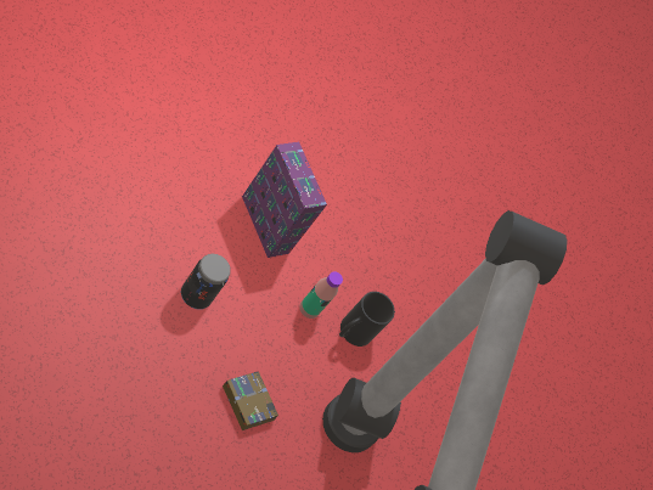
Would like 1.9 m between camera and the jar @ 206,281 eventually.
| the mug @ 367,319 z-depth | 2.73 m |
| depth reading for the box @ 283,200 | 2.74 m |
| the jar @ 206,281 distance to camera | 2.62 m |
